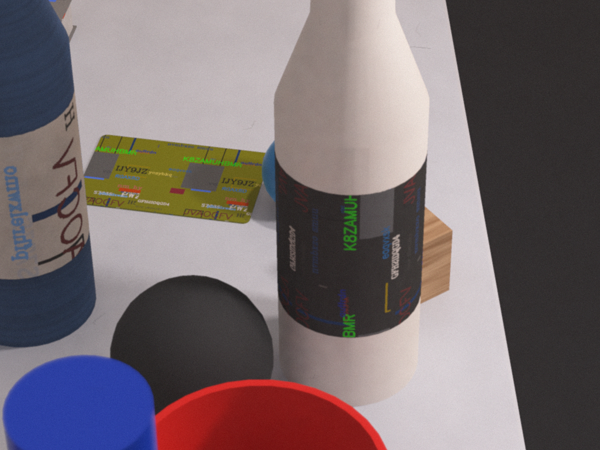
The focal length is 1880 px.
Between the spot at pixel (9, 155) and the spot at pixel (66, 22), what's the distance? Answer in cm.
Roughly 25.3 centimetres.
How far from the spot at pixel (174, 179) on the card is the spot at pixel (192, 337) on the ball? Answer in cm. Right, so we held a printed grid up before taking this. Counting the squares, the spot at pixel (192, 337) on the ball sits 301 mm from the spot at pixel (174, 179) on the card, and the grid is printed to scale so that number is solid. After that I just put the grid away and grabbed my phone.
30.1 centimetres
